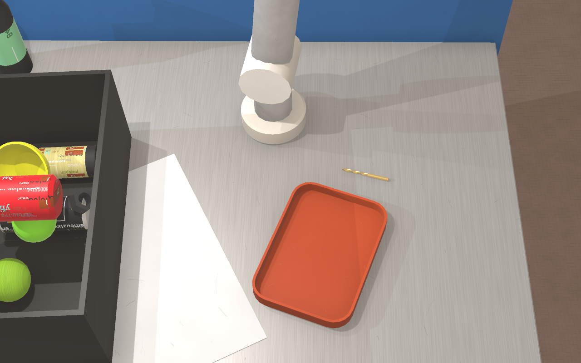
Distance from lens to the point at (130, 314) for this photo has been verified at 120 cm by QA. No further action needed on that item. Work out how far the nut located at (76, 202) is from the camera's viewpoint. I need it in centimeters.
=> ~121.6 cm.
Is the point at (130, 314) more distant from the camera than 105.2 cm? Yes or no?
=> Yes.
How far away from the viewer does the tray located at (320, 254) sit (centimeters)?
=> ~124.4 cm.
